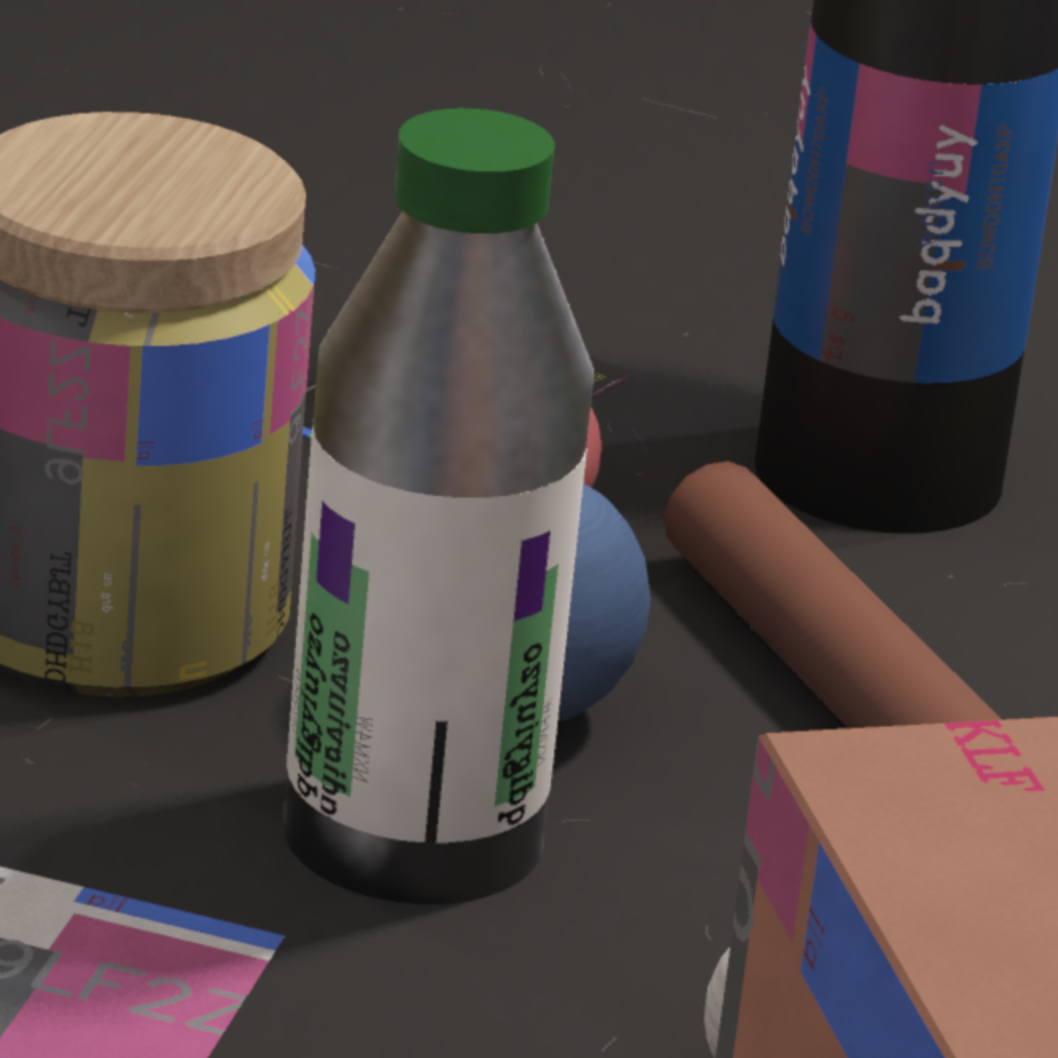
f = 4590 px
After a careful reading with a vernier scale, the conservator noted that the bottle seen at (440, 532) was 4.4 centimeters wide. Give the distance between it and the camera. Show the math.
Physical size ≈ 4.4 cm (your figure)
Endpoints: (307, 492), (578, 520)
Size in the image = √((578 - 307)² + (520 - 492)²) = 272 px
Depth = focal length × physical size / size in the image = 4590 × 4.4 / 272 = 74.2 cm
